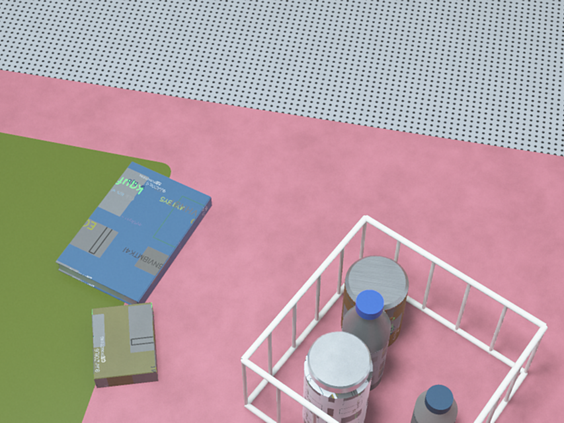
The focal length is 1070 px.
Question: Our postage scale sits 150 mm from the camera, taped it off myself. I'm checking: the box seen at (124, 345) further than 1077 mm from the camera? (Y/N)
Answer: Y

